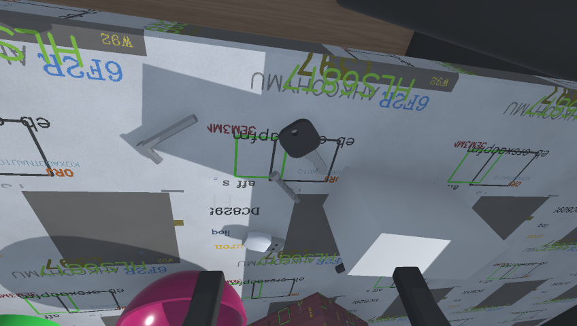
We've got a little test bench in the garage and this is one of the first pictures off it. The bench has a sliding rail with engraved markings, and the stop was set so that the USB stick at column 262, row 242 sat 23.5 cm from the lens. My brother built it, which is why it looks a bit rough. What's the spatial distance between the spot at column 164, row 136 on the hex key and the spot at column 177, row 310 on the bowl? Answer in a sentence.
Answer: I get 23.1 cm.
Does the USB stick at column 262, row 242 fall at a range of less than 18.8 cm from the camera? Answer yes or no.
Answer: No.
